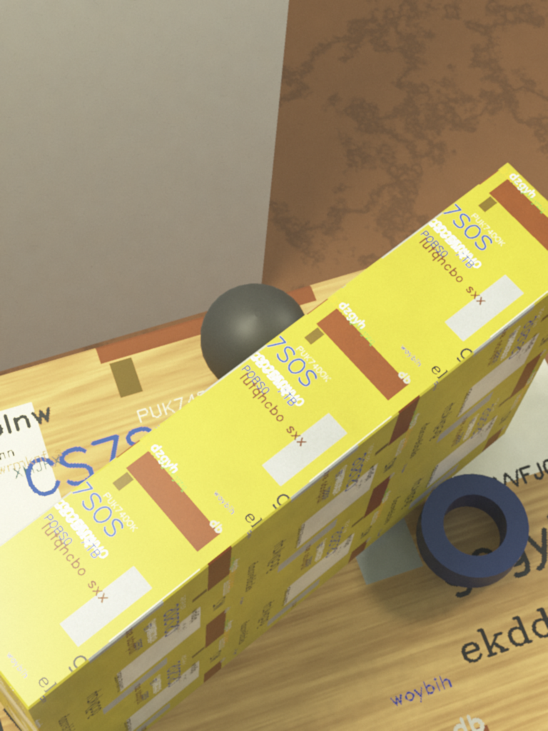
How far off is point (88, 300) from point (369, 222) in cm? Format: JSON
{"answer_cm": 34.6}
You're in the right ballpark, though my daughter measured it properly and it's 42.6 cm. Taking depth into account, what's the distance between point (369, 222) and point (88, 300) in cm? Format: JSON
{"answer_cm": 42.6}
